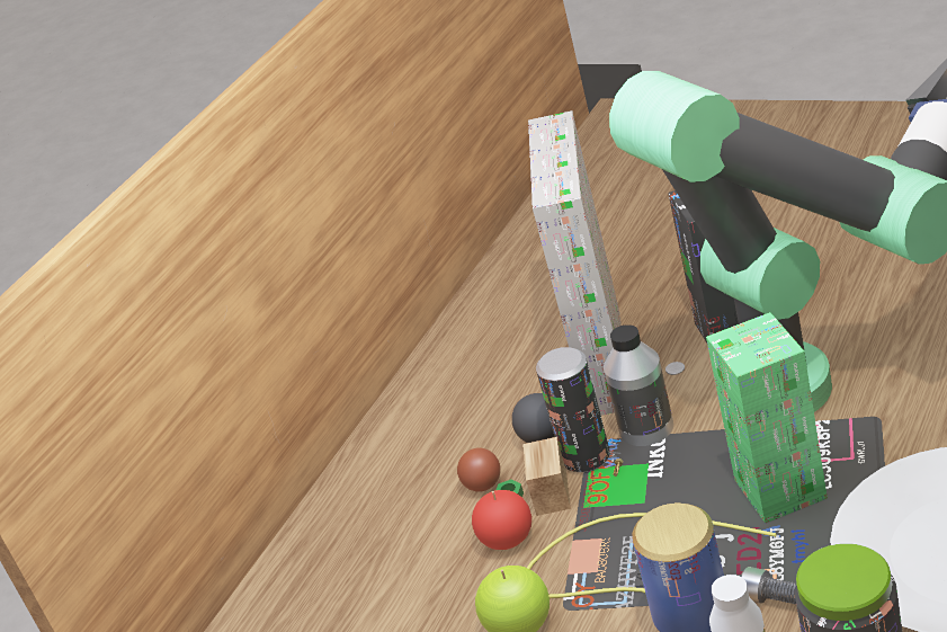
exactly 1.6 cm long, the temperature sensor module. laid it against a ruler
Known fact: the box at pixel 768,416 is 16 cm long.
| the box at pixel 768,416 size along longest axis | 16 cm |
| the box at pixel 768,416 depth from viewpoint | 119 cm |
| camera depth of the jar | 103 cm |
